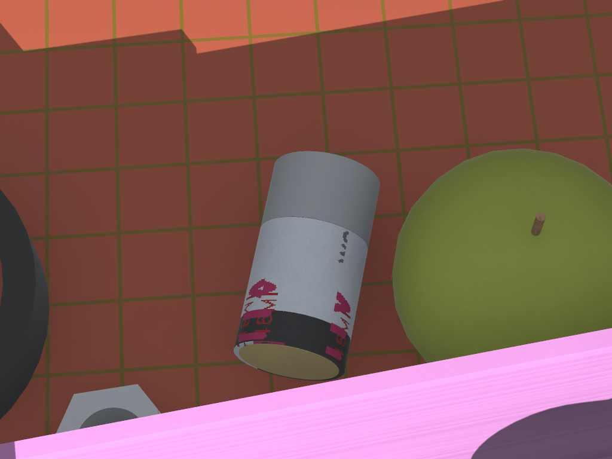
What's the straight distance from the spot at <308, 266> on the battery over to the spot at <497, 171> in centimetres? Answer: 6.1
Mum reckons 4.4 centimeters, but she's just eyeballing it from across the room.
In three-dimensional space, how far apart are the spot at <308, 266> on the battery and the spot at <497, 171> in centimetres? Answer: 6.1
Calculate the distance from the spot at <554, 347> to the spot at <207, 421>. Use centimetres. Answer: 7.8
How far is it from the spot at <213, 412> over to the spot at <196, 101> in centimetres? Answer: 18.3
